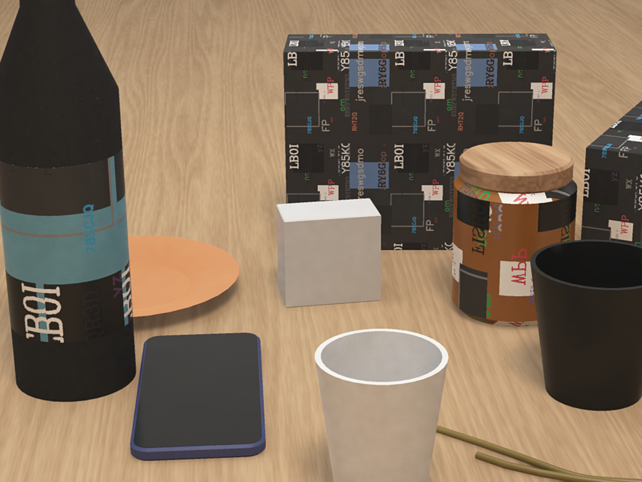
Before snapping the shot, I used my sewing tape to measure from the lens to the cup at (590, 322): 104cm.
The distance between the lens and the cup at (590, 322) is 104cm.
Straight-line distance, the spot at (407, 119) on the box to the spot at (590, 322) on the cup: 39cm.
